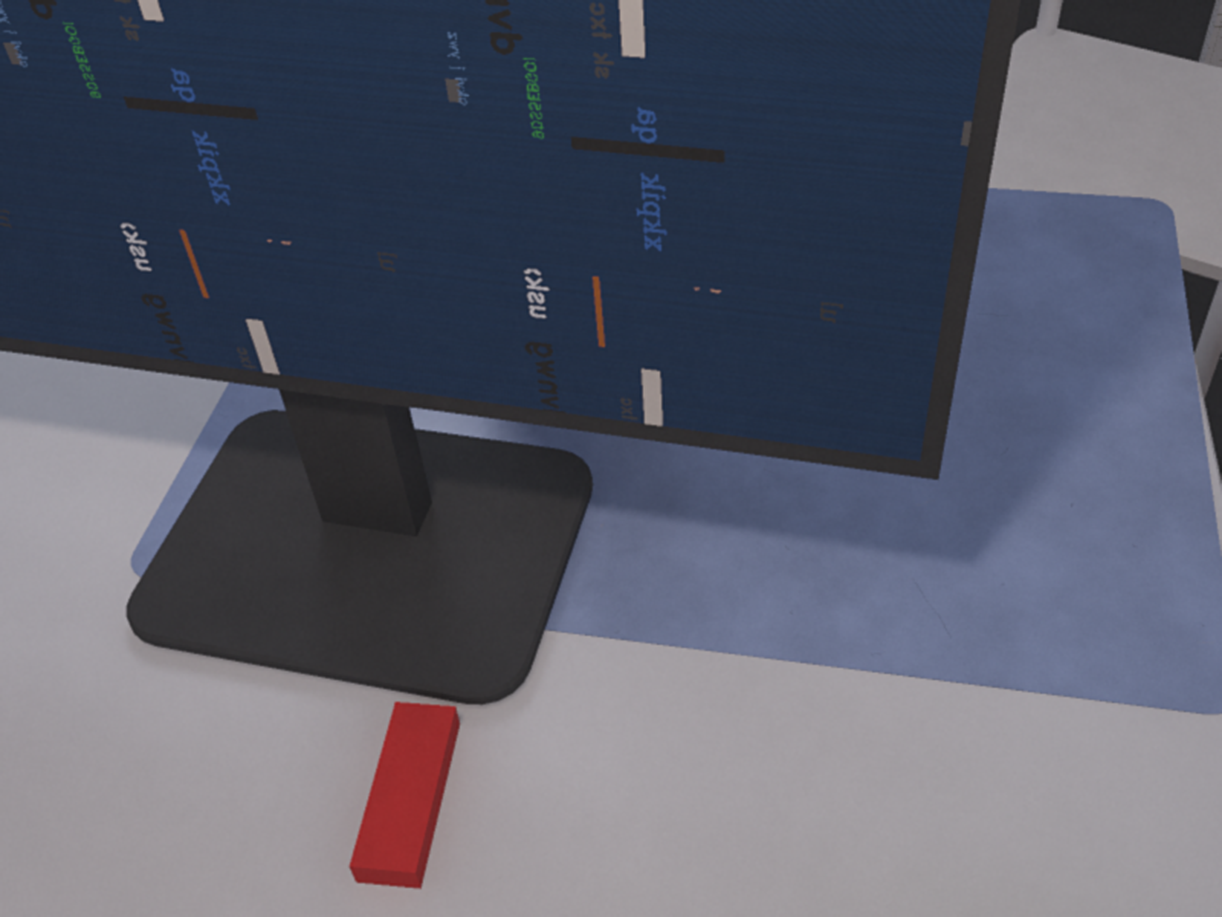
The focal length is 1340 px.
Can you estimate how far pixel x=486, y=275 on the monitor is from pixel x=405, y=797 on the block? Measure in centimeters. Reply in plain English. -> About 23.8 centimetres, straight-line.
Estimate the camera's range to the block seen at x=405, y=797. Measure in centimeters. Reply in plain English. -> About 60.8 centimetres from the camera.
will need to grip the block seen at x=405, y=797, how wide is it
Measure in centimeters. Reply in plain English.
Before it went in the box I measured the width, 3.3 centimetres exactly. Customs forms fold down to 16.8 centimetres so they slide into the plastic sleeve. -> I'll go with the given 3.3 centimetres.
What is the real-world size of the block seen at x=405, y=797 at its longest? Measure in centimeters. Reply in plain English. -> It's 8.6 centimetres long.
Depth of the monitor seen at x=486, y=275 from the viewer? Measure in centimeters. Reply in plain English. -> Depth: 55.7 centimetres.
